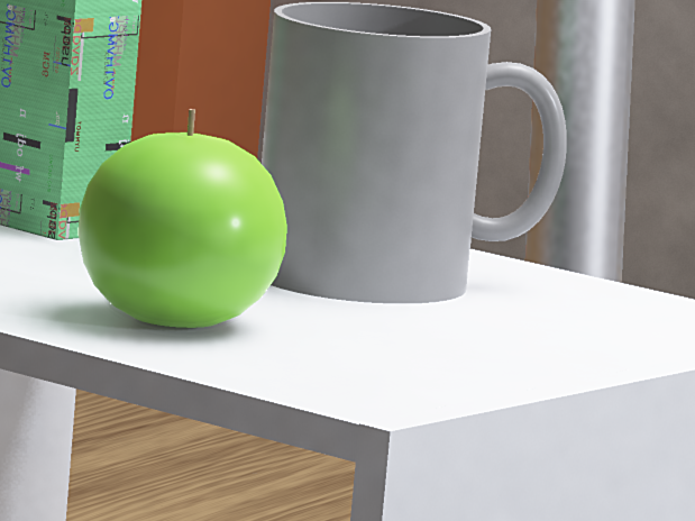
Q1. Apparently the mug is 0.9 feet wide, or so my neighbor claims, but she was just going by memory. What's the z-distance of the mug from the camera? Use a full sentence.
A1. Along the camera's viewing axis, the mug is 6.6 feet out.

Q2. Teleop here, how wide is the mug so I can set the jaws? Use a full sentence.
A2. The mug measures 0.4 feet across.

